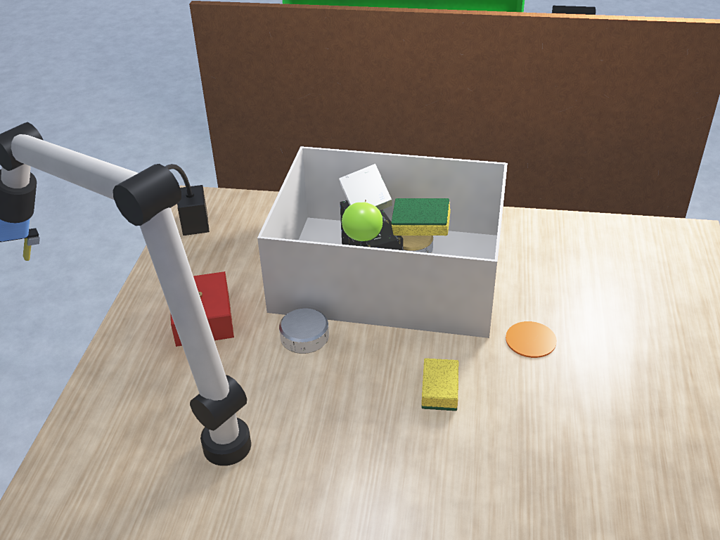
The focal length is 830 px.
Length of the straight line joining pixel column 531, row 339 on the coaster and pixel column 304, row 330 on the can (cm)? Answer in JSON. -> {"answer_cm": 39}
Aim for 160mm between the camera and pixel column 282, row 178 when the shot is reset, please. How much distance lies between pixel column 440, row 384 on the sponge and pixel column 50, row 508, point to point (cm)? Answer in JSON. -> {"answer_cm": 60.6}
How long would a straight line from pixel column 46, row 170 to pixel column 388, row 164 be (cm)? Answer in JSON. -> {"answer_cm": 65.9}
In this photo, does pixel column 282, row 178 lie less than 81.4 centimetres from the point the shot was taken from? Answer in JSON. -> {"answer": false}
